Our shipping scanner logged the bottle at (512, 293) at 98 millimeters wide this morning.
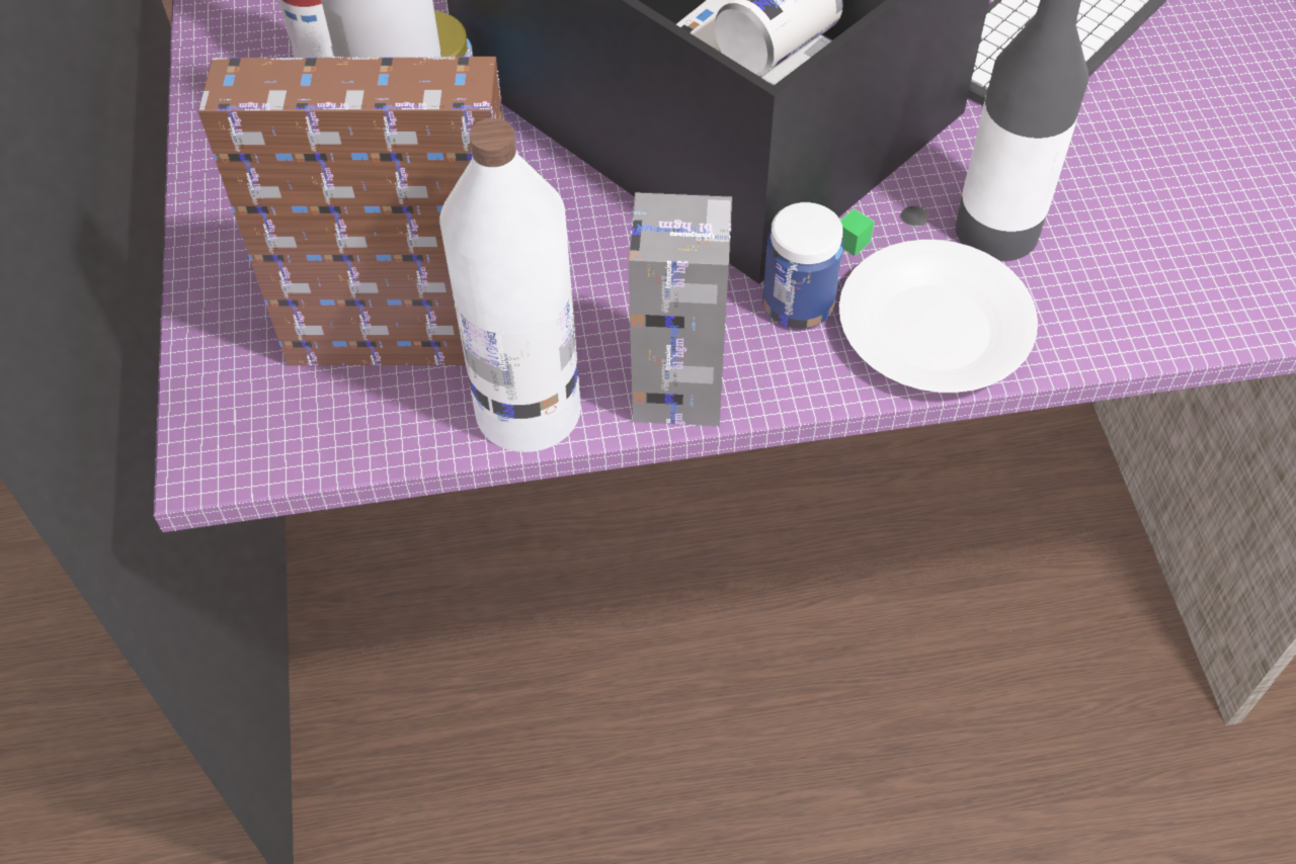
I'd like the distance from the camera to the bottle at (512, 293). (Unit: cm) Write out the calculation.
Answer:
True span ≈ 9.8 cm (given)
Opposite edges: (453, 289), (569, 280)
Span in pixels = √((569 − 453)² + (289 − 280)²) = 116 px
Focal length ≈ 1450 px
Depth = focal length × true span ÷ span in pixels = 1450 × 9.8 ÷ 116 = 122.5 cm
